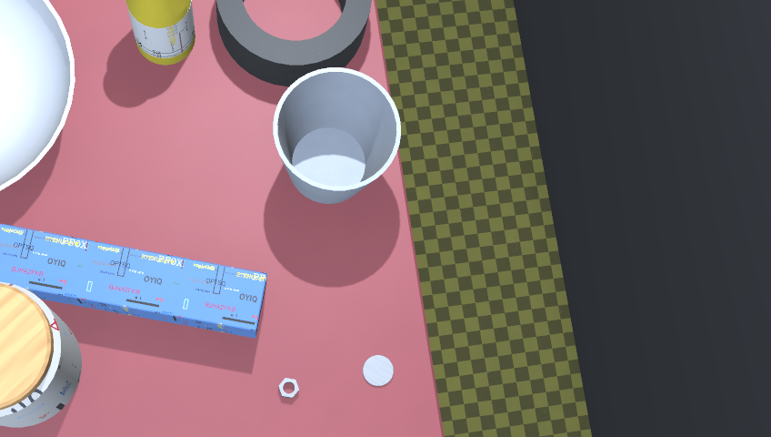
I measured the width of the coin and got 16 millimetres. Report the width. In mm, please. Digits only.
16

